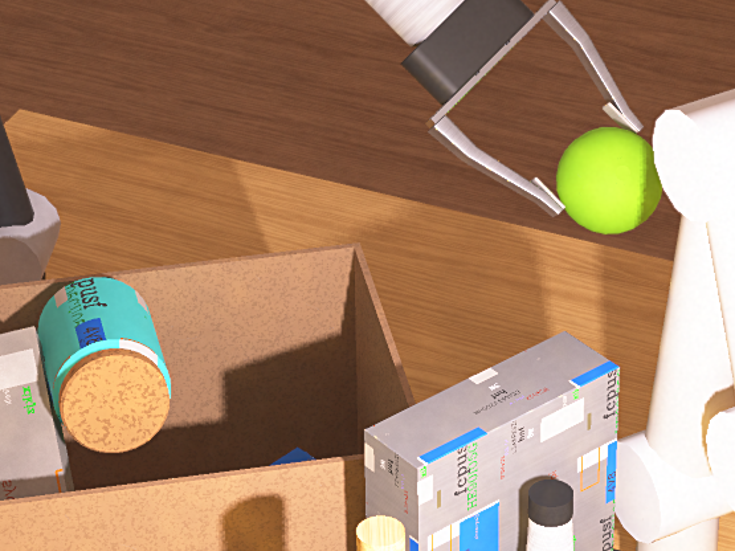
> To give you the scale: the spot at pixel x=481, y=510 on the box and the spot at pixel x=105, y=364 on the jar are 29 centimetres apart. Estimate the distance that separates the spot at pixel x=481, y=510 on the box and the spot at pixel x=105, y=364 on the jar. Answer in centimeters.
29 centimetres
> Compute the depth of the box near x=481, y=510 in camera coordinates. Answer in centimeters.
Approximately 217 centimetres
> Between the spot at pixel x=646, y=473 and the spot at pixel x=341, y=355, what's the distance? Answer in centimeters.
Approximately 32 centimetres
